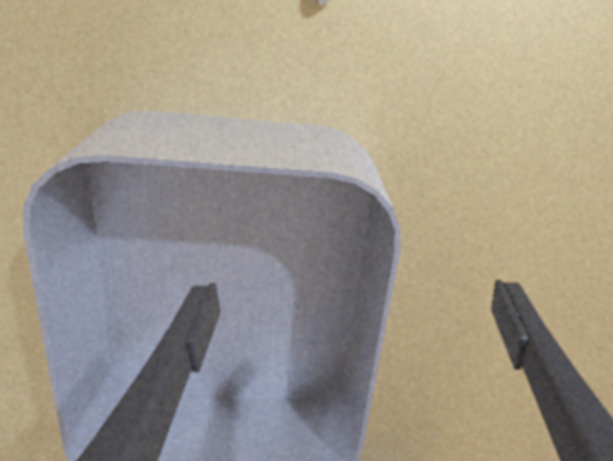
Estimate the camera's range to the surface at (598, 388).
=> approx. 328 millimetres
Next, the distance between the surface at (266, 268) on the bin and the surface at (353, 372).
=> approx. 76 millimetres
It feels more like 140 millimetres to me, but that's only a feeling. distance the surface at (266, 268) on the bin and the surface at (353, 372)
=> approx. 76 millimetres
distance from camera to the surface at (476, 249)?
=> approx. 275 millimetres
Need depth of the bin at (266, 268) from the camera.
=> approx. 273 millimetres
